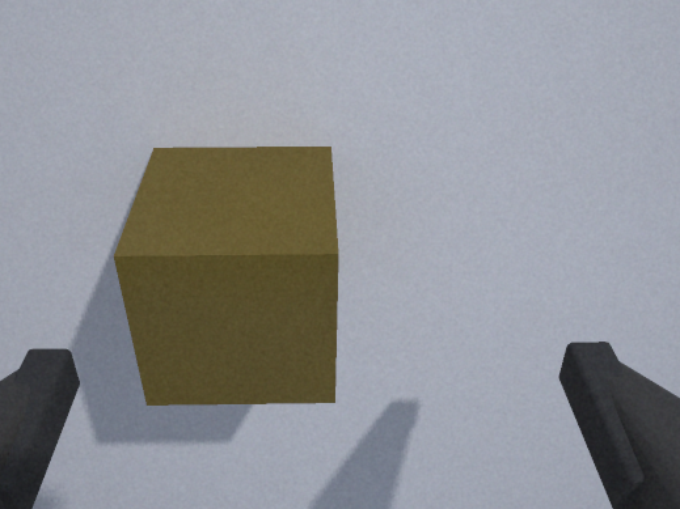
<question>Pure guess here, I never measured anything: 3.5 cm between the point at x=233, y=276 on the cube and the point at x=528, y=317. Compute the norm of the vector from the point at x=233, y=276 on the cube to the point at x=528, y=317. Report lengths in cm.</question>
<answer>7.6 cm</answer>
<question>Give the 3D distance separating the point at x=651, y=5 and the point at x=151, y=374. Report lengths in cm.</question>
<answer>9.8 cm</answer>
